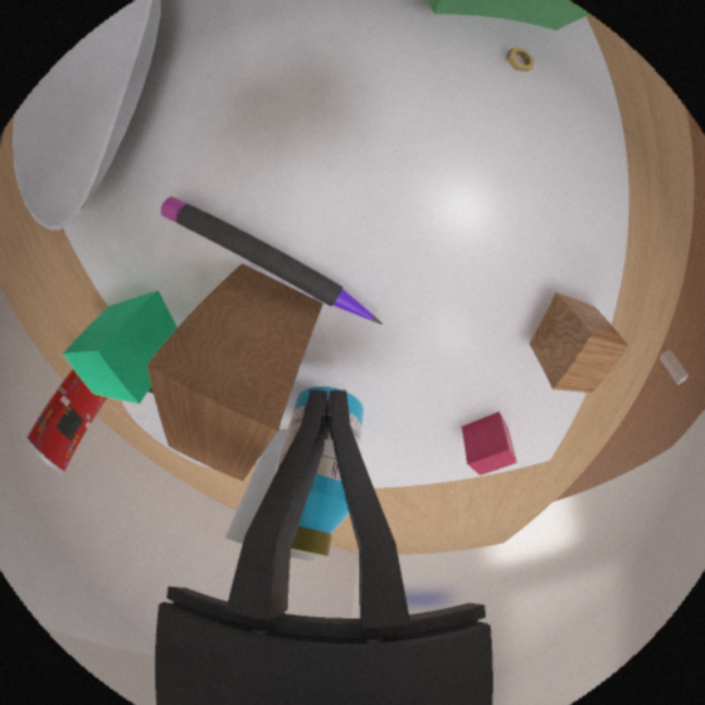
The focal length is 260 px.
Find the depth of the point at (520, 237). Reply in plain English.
8.8 cm or so.
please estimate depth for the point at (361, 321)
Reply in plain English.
I'd say 12.9 cm.
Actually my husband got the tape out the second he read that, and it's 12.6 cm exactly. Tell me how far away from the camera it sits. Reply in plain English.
Based on your figure, 12.6 cm.
